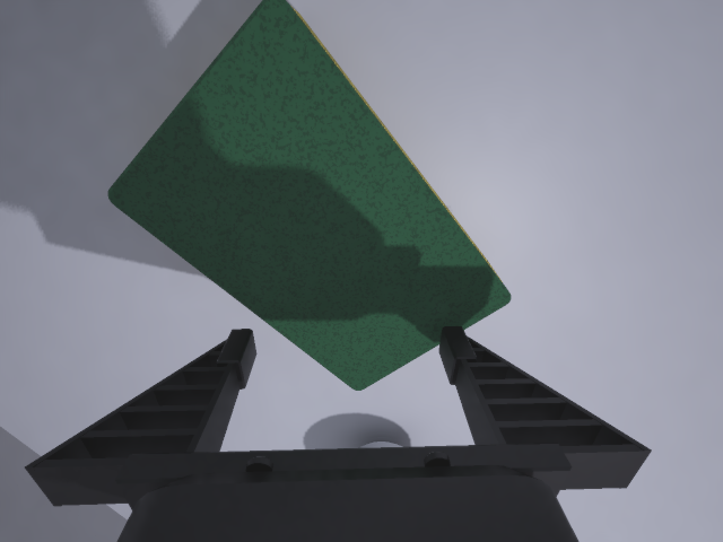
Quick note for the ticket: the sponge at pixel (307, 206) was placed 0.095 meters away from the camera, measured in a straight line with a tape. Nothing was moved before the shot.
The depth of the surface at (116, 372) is 0.162 meters.
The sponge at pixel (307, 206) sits 0.095 meters from the camera.
